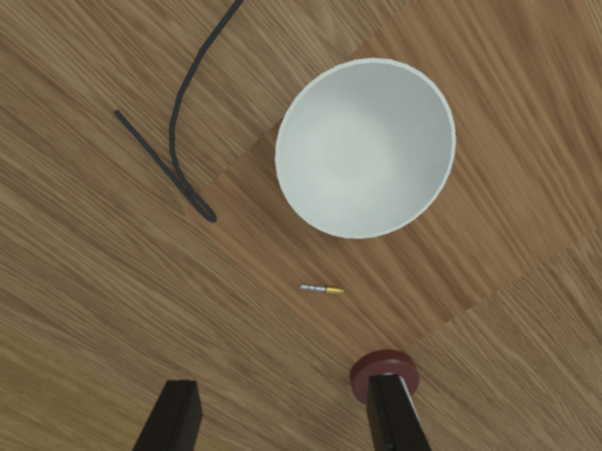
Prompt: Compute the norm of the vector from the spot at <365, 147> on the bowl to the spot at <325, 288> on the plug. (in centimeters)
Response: 16.4 cm.

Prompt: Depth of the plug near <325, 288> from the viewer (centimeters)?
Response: 39.3 cm.

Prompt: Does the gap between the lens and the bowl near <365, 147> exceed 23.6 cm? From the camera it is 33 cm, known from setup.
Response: Yes.

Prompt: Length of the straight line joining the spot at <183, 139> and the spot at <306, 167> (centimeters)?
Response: 11.8 cm.

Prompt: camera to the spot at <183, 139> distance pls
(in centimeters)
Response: 32.2 cm.

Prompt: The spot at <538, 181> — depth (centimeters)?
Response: 35.9 cm.

